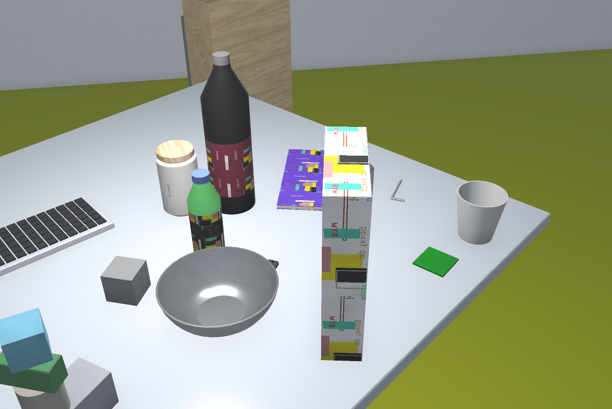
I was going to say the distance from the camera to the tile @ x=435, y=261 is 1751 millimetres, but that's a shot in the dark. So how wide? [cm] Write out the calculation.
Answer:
Depth ~ 106.7 cm
Endpoints: (420, 254), (451, 268)
Size in pixels = sqrt((451 - 420)**2 + (268 - 254)**2) = 34 px
Focal length ~ 610 px
Physical size = depth * size in pixels / focal length = 106.7 * 34 / 610 = 5.9 cm
